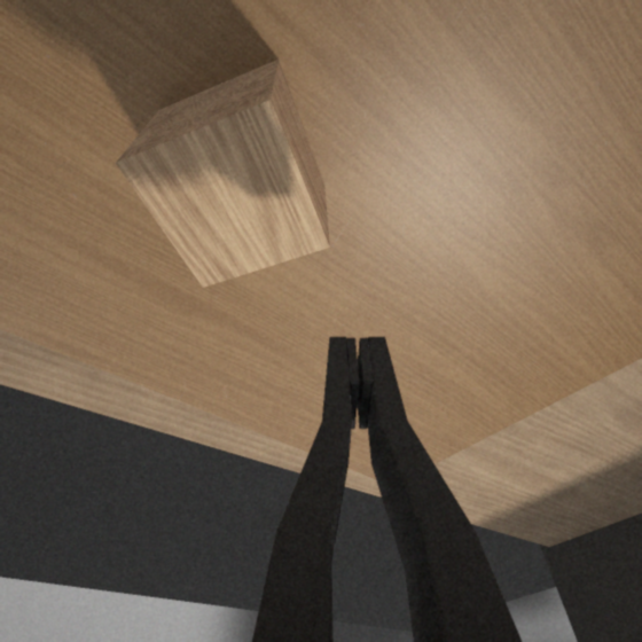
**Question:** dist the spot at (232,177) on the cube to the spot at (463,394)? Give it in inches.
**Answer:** Approximately 9.9 in

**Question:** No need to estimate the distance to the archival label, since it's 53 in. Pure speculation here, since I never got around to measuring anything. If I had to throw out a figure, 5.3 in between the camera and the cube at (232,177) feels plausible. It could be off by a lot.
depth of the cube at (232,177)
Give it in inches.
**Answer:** Approximately 5.5 in

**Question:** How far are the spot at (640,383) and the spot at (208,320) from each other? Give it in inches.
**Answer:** Approximately 12.7 in

